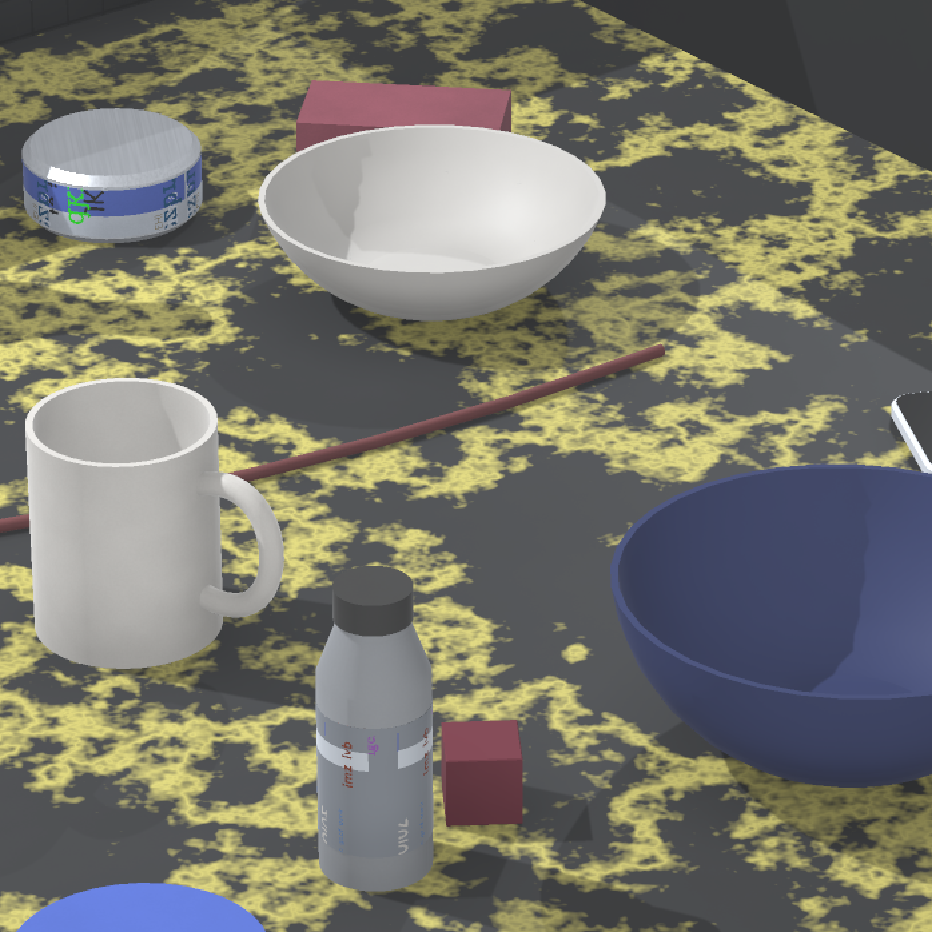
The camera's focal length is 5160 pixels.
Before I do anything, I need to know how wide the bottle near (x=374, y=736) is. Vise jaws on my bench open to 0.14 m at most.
roughly 0.04 m
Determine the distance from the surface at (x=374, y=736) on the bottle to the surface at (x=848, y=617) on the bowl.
roughly 0.26 m
